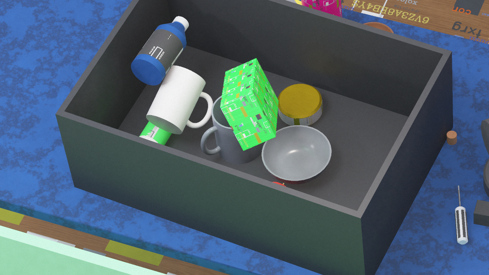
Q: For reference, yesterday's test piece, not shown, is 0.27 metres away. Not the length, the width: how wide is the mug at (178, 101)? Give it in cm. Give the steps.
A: Depth ~ 381.6 cm
Edges: (158, 91), (210, 116)
Size in the image = sqrt((210 - 158)**2 + (116 - 91)**2) = 58 px
Focal length ~ 2040 px
Physical size = depth * size in the image / focal length = 381.6 * 58 / 2040 = 10.8 cm
